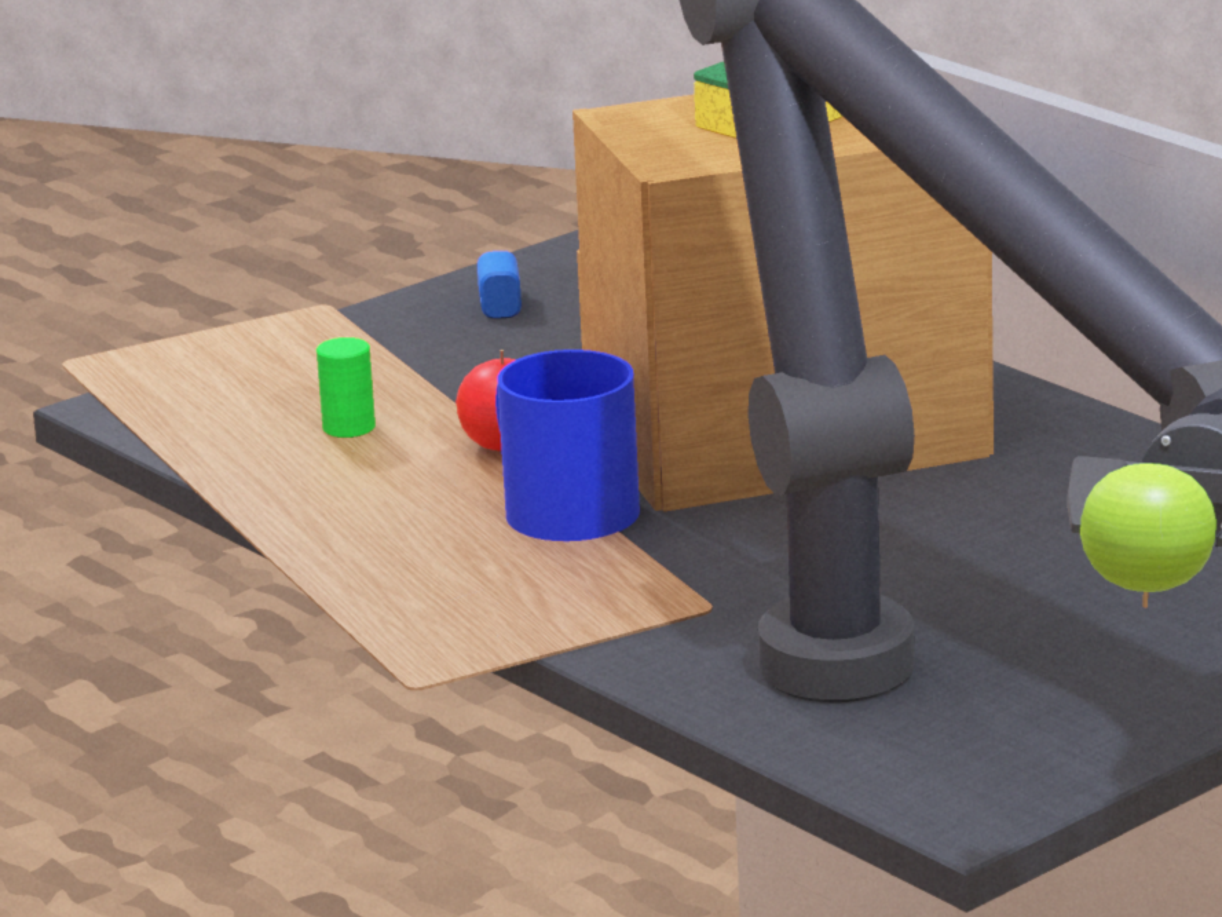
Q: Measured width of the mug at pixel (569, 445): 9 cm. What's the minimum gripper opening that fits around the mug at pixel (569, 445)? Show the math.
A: Physical size = 9.0 cm (given)
Answer: 9.0 cm
